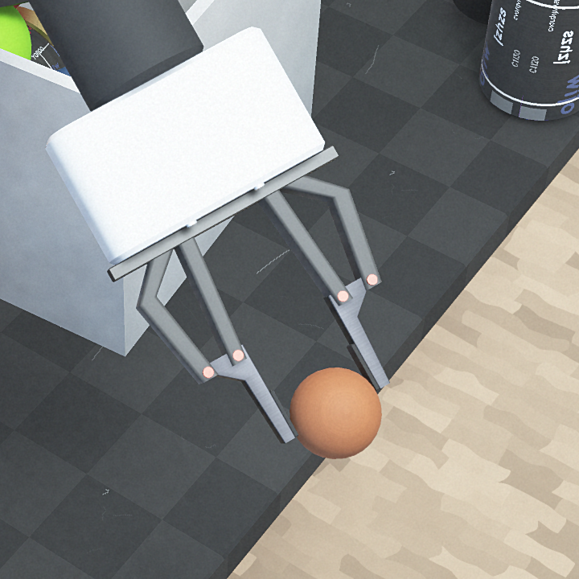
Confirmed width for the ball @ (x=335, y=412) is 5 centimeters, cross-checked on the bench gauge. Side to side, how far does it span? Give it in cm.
5

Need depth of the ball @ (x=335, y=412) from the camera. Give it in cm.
102.2

